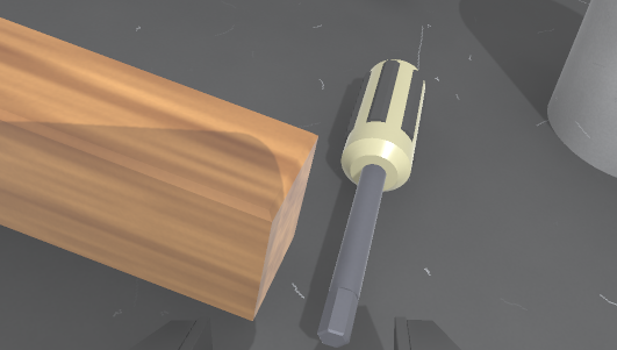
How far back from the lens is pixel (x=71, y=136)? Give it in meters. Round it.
0.1m

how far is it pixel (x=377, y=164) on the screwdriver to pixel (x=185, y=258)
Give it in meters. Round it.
0.05m

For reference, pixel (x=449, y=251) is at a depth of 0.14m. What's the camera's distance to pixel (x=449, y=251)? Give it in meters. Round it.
0.14m

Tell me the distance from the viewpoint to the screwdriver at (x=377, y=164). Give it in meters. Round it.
0.14m

